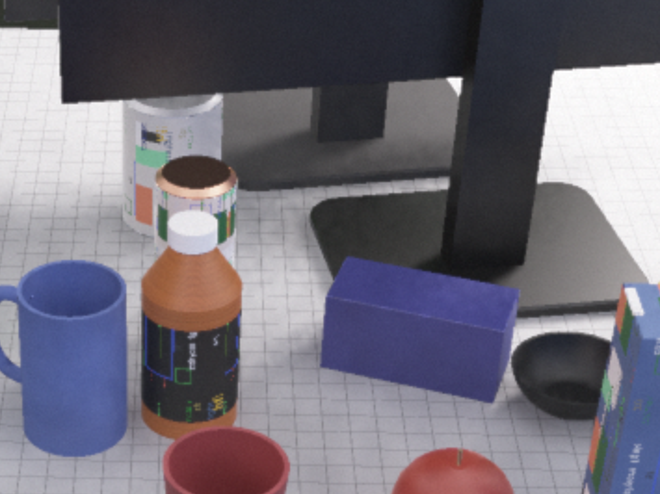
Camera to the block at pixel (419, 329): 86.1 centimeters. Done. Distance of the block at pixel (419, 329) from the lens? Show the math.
Depth = 86.1 cm (your figure)
No estimate is needed, so the answer is 86.1 cm.
